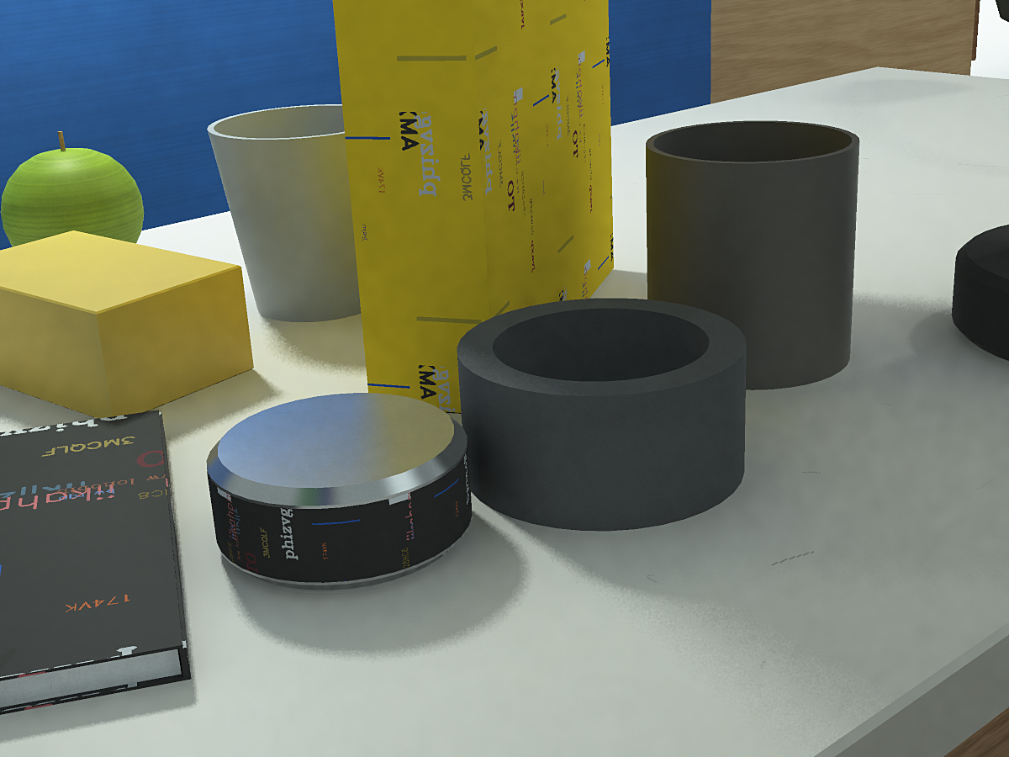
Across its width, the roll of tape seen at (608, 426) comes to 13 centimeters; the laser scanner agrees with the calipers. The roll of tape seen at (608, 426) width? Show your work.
Real size: about 13.0 cm (your figure)
So the width is 13.0 cm.
